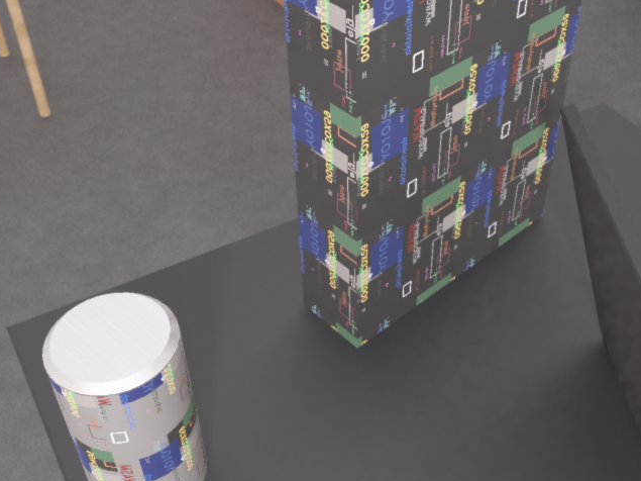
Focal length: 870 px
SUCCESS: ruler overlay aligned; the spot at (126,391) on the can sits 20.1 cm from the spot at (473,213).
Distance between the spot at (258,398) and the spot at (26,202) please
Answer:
125.8 cm
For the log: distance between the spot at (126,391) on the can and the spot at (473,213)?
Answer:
20.1 cm
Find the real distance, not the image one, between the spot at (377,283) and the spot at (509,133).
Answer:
9.5 cm
